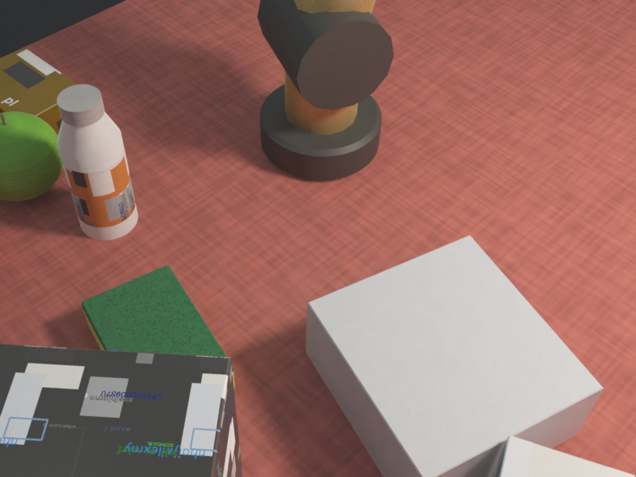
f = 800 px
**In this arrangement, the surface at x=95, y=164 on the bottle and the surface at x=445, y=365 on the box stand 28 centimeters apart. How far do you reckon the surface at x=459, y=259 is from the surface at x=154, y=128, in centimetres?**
31.6 centimeters

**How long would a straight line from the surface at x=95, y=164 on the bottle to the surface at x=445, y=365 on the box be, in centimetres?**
28 centimeters

